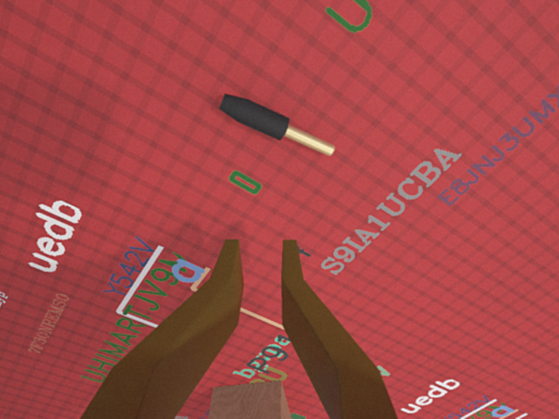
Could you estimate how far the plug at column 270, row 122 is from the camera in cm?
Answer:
I'd estimate 12 centimetres.
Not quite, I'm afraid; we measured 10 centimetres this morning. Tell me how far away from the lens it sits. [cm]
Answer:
The camera is 10 centimetres from the plug at column 270, row 122.
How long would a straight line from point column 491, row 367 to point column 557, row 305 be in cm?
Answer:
I get 5 centimetres.
